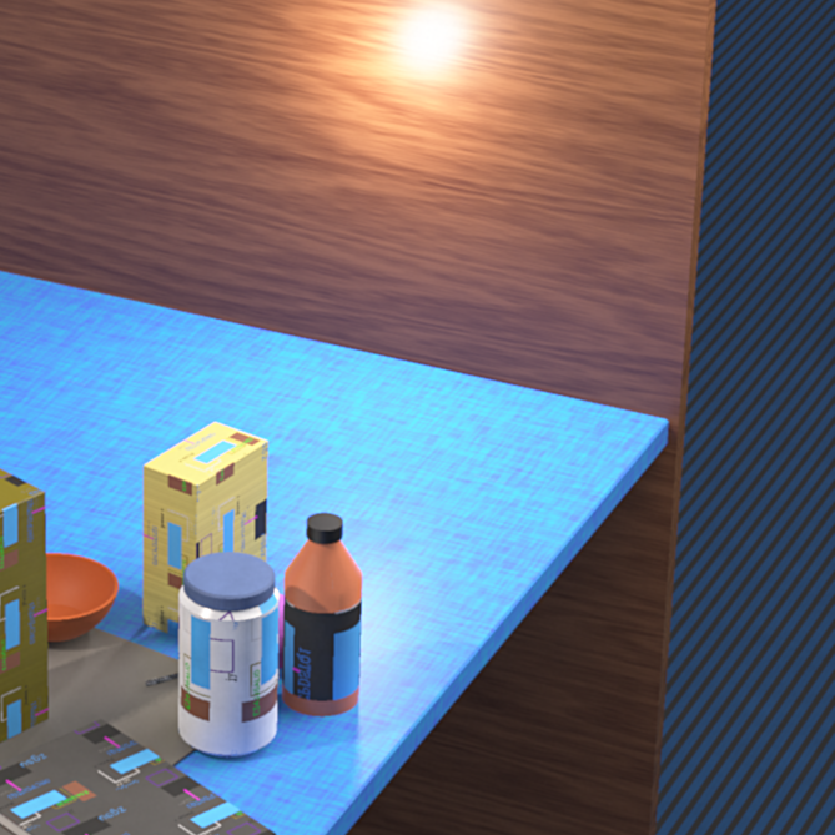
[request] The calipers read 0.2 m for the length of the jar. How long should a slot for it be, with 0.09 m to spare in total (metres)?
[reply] 0.29 m
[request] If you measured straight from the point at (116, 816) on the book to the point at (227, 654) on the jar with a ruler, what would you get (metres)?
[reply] ~0.19 m
